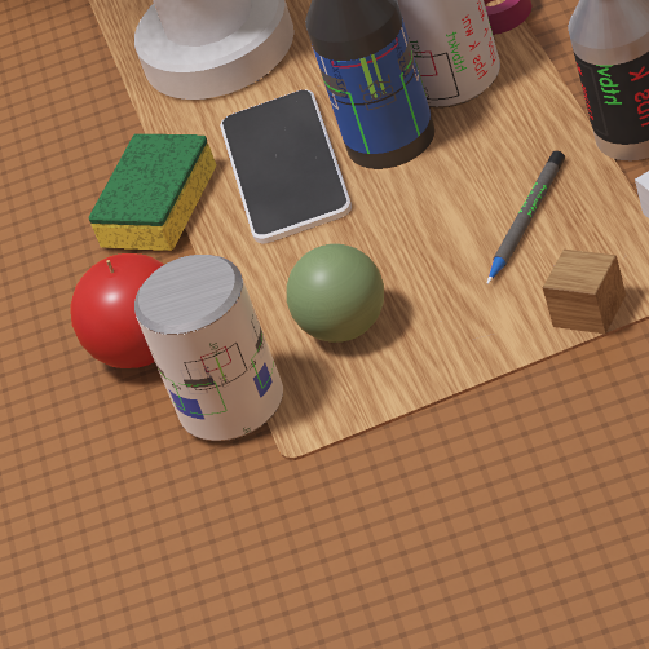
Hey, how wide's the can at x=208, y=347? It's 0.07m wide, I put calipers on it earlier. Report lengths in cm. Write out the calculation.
Real size = 7.0 cm (from the question)
There's nothing to calculate: the width is 7.0 cm.
